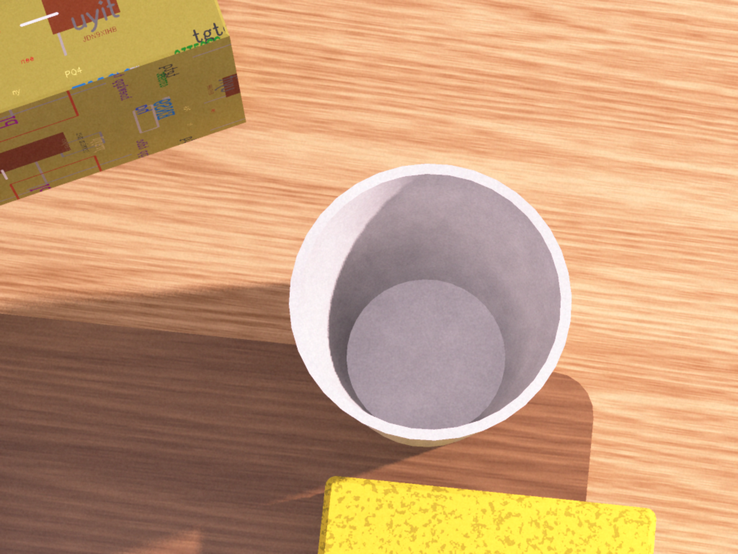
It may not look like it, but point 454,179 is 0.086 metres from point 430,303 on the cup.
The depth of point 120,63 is 0.759 metres.
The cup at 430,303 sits 0.834 metres from the camera.
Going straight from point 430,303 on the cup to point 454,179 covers 0.086 metres.
